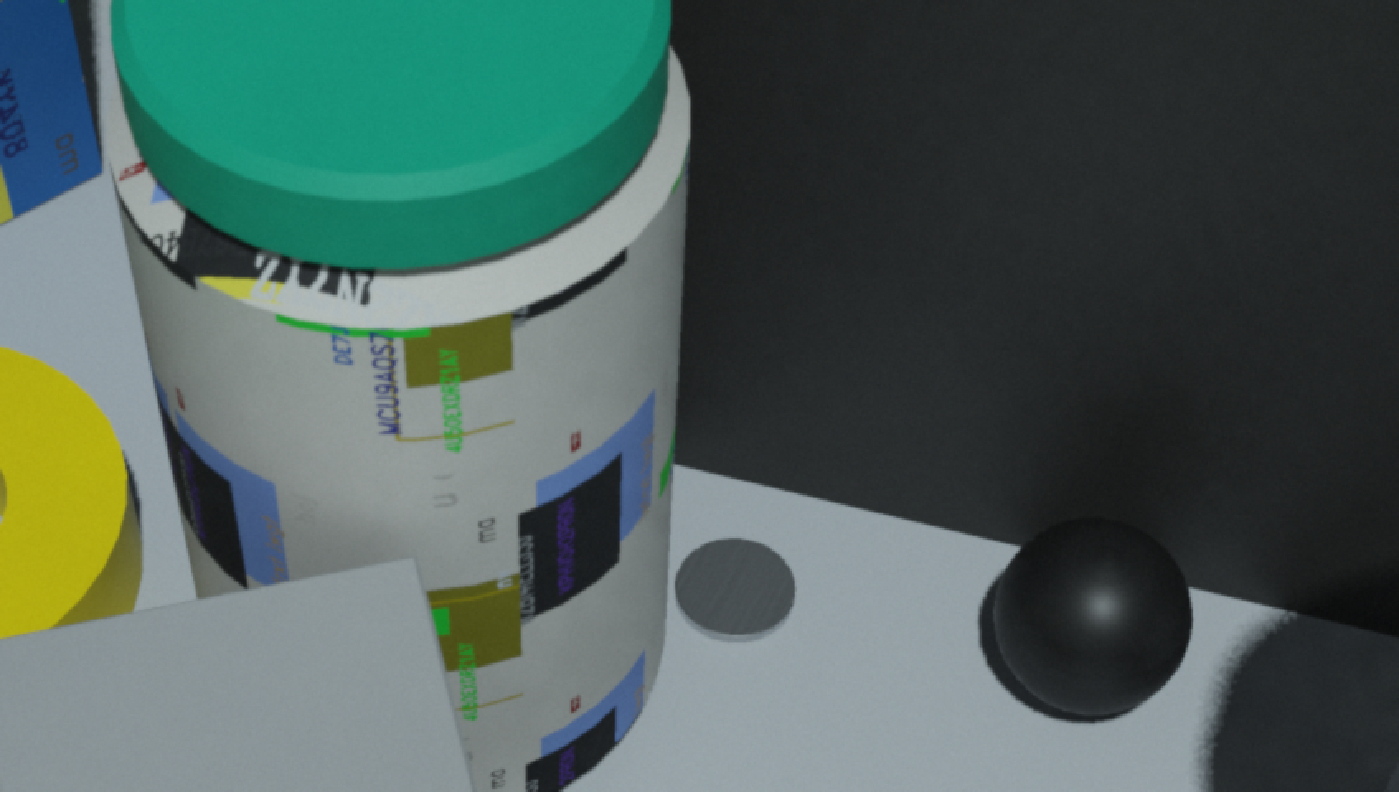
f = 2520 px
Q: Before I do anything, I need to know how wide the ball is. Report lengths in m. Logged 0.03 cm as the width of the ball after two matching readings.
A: That 0.03 cm doesn't fit this picture. I'd estimate 0.03 meters.
